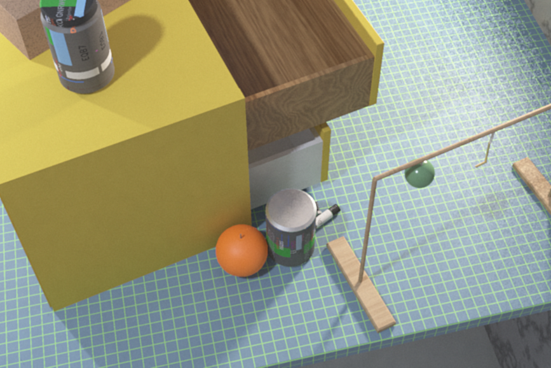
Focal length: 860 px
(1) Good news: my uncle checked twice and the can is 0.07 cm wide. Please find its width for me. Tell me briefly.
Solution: That 0.07 cm doesn't fit this picture. I'd estimate 0.07 m.
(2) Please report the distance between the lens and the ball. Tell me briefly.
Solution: I'd say 1.1 m.
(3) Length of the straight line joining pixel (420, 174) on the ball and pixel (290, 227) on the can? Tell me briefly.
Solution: My estimate is 0.223 m.
